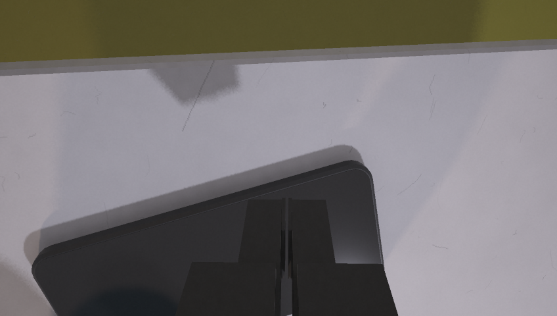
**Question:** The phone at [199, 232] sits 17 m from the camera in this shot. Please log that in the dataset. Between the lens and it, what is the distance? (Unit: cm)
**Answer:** That 17 m doesn't fit this picture. I'd estimate 16.7 centimetres.

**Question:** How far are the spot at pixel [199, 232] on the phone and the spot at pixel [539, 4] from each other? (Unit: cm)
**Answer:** 124.2 centimetres.

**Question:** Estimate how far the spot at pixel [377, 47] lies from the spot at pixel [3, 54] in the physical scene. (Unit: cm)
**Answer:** 95.3 centimetres.

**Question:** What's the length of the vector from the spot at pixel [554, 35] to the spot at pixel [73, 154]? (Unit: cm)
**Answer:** 132.6 centimetres.

